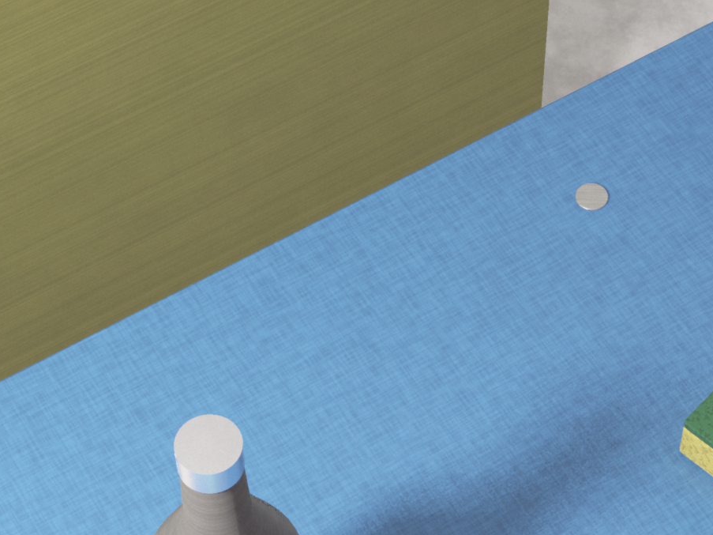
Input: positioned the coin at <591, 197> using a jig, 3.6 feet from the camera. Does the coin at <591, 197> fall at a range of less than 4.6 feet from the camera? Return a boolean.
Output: true
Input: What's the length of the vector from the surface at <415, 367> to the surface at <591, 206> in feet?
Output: 0.4 feet
